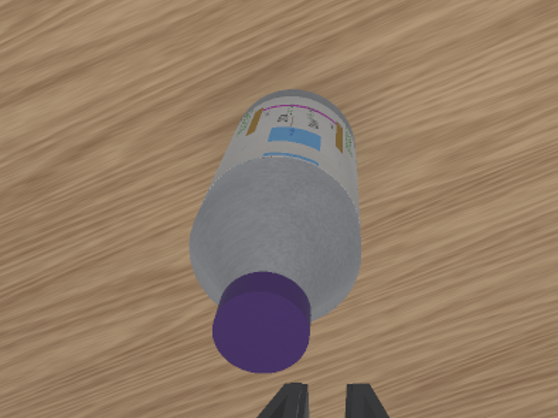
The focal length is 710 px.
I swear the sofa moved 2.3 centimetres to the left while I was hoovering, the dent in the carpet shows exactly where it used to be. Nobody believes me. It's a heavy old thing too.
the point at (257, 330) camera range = 21.7 centimetres
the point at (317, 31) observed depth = 36.1 centimetres
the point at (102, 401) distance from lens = 46.1 centimetres
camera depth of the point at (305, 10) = 35.8 centimetres
